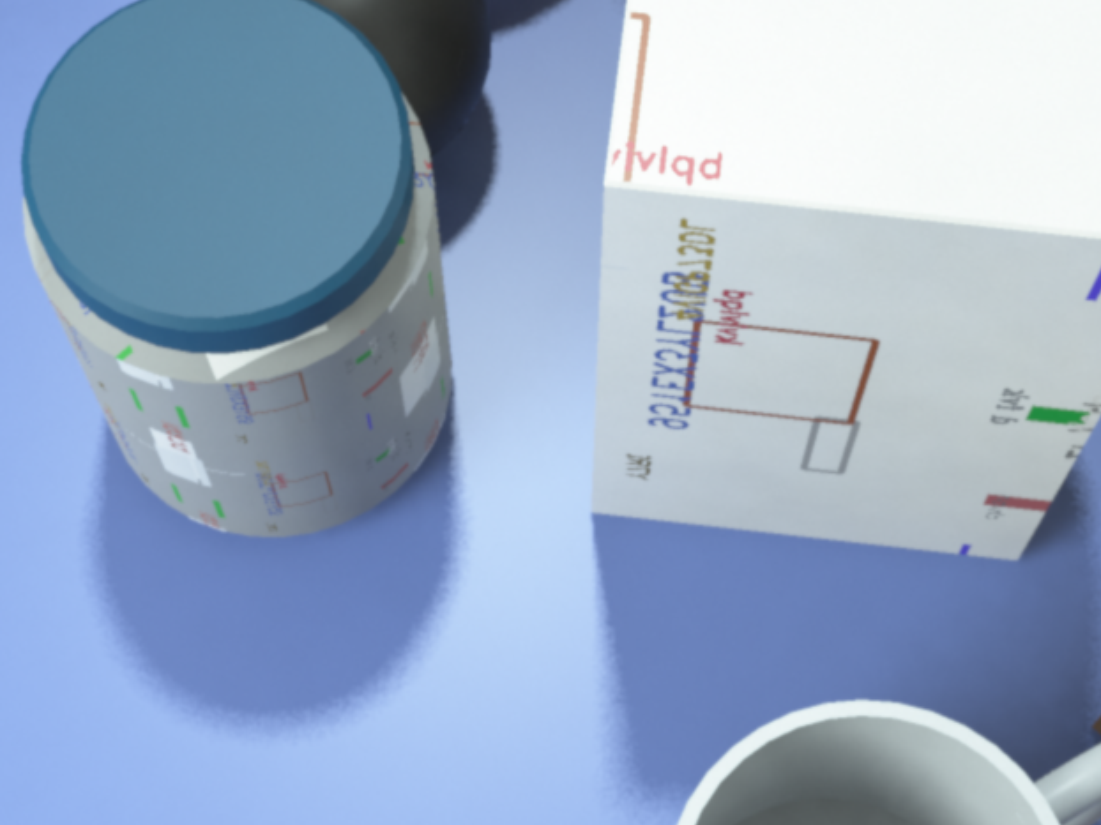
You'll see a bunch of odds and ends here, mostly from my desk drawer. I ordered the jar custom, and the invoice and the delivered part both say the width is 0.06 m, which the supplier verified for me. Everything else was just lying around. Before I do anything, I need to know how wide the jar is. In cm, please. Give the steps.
Physical size ~ 6.0 cm, as given
There's nothing to calculate: the width is 6.0 cm.
